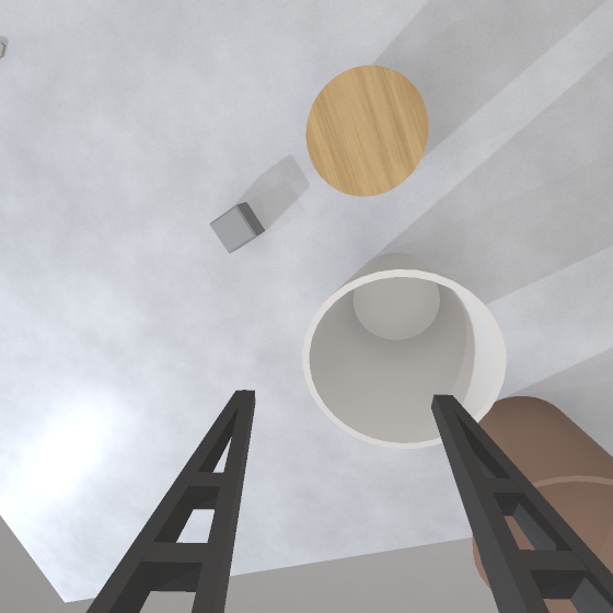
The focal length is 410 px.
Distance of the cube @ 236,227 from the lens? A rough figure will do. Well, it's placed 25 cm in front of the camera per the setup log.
25 cm
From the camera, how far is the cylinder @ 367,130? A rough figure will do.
19 cm
